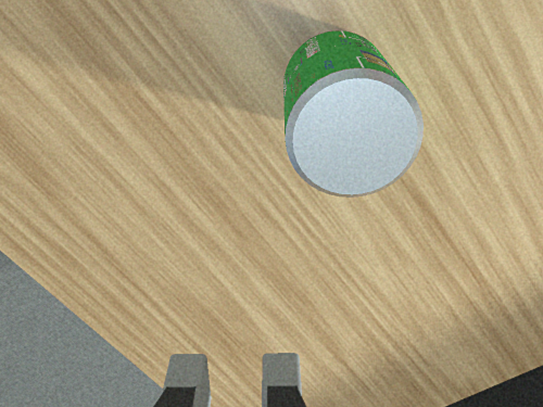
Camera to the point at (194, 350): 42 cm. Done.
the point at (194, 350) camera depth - 42 cm
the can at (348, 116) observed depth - 22 cm
